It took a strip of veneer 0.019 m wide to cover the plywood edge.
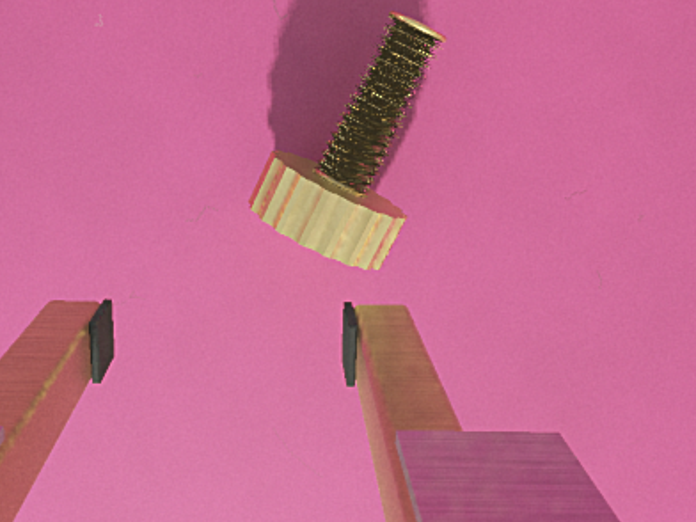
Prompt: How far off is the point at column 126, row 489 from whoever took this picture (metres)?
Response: 0.264 m

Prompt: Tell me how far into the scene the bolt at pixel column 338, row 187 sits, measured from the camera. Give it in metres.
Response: 0.215 m

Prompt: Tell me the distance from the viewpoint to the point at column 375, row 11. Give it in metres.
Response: 0.231 m

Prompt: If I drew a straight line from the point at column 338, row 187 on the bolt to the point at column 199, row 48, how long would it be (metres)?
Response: 0.055 m

